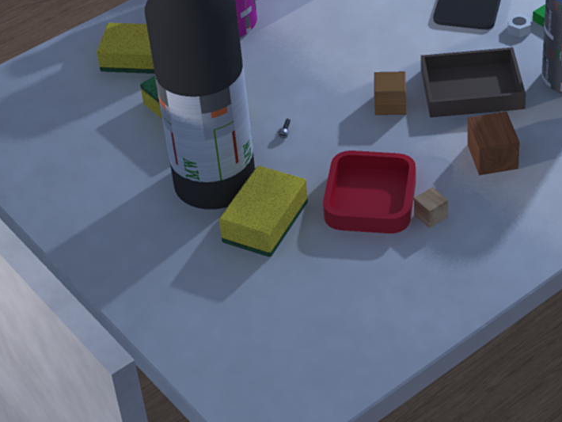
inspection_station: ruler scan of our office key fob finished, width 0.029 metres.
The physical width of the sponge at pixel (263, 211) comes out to 0.06 metres.
